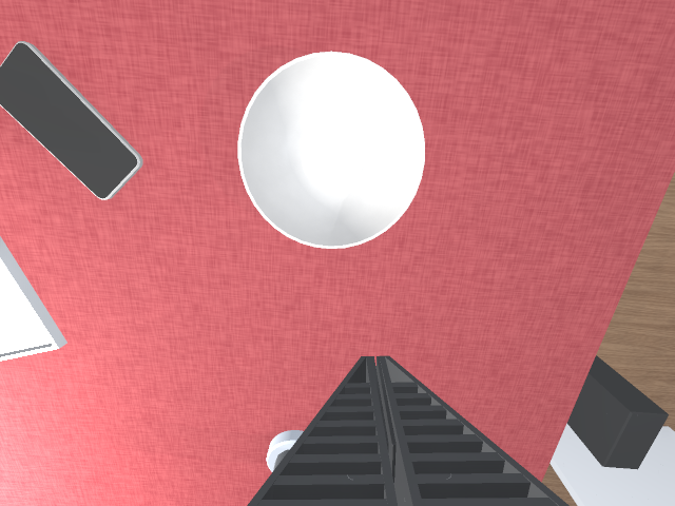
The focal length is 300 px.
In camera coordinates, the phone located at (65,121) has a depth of 31 centimetres.
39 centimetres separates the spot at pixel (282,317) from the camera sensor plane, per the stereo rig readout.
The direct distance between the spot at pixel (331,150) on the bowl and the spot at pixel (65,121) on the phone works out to 28 centimetres.
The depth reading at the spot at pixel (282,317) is 39 centimetres.
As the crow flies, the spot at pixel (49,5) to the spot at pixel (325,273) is 38 centimetres.
